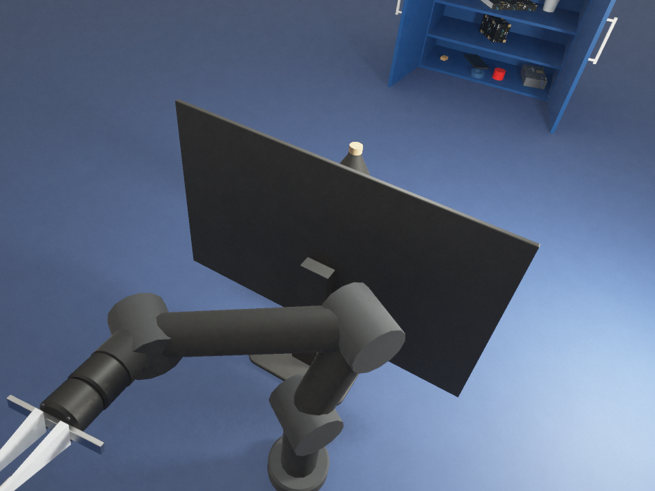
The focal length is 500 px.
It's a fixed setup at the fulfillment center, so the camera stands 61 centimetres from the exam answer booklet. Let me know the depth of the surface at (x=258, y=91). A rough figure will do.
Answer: around 189 centimetres
